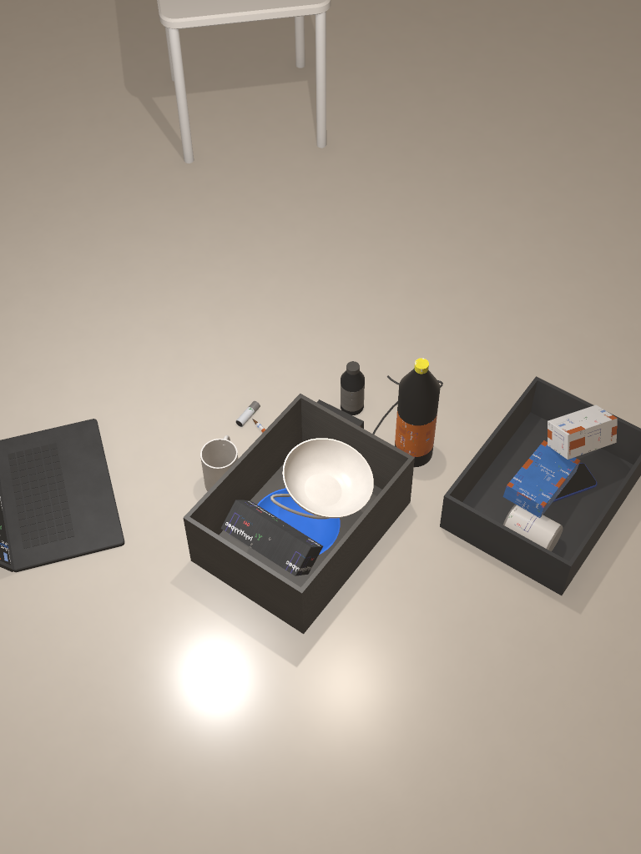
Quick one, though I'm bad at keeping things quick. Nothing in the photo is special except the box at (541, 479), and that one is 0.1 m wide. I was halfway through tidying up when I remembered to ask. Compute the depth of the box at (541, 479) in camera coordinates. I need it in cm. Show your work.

True size ≈ 10.0 cm (your figure)
Edge pixels: (523, 464), (559, 492)
Size in the image = √((559 - 523)² + (492 - 464)²) = 46 px
Focal length ≈ 1180 px
Distance = focal length × true size / size in the image = 1180 × 10.0 / 46 = 256.5 cm
